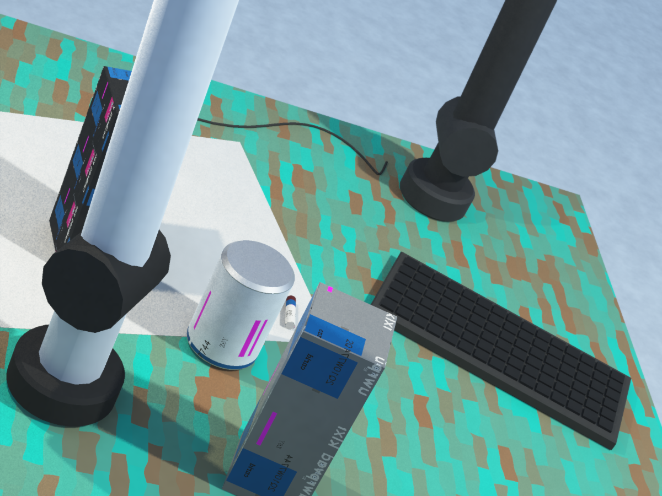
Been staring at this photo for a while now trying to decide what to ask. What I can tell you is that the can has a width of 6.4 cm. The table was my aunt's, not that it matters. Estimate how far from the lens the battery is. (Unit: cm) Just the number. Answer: 127.7
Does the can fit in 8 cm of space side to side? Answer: Yes.
